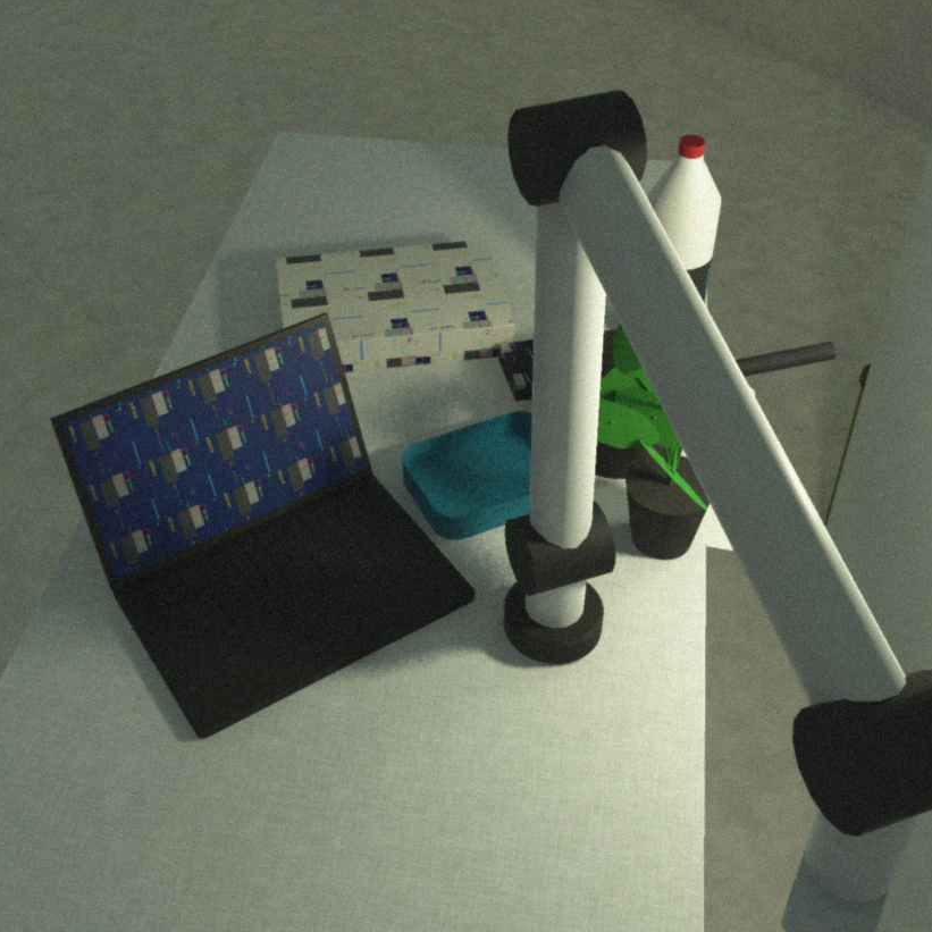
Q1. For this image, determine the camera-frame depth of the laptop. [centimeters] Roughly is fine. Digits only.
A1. 149

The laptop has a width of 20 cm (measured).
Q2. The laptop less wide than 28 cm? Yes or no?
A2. yes

